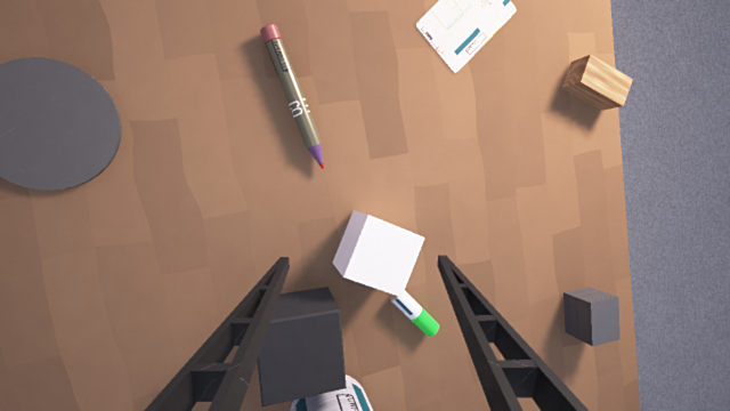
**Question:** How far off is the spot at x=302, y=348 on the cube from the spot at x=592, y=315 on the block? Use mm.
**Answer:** 268

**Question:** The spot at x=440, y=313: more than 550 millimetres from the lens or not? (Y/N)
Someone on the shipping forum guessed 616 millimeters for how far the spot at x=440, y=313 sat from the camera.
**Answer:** N

